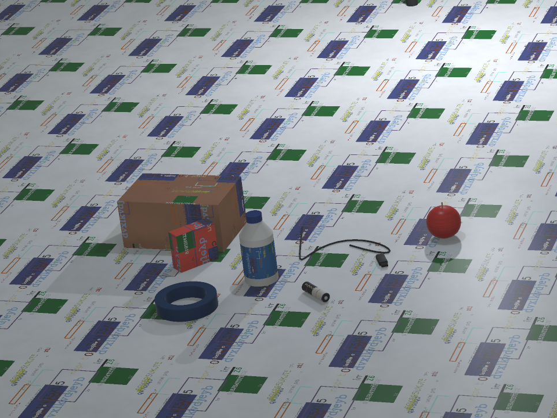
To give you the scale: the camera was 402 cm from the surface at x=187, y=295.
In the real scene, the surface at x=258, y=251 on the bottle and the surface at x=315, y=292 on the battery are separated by 14 cm, point to point.
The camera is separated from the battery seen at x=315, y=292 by 395 cm.
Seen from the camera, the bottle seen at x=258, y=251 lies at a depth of 400 cm.
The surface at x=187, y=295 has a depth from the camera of 402 cm.
